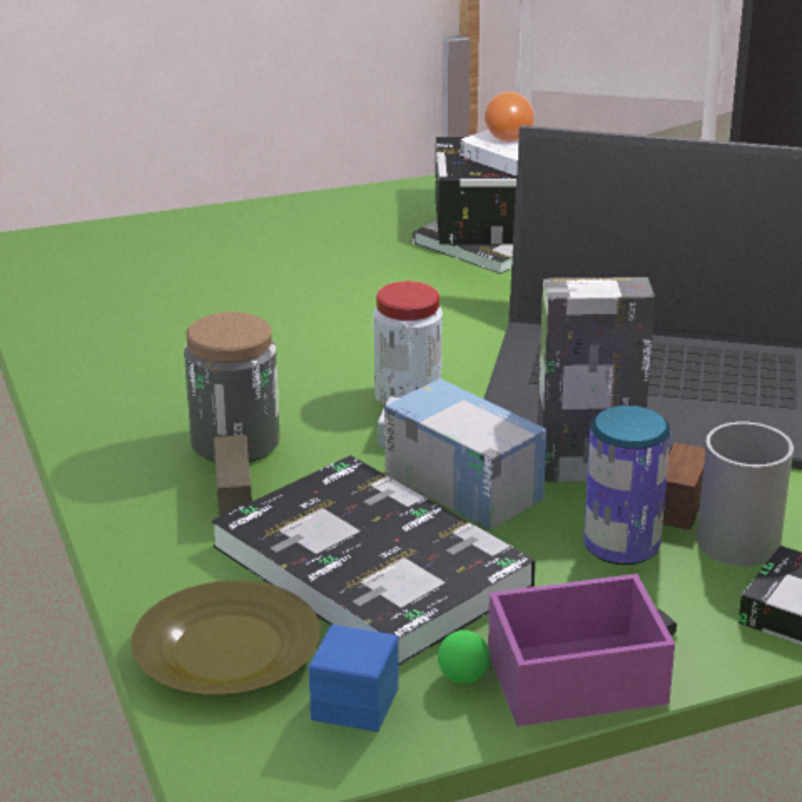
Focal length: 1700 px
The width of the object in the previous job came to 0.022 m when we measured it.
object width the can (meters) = 0.06
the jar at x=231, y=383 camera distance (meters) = 1.5
